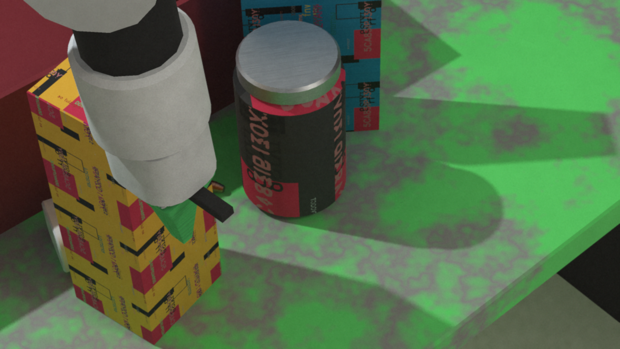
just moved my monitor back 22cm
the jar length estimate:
14.1cm
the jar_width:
7.4cm
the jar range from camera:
92.5cm
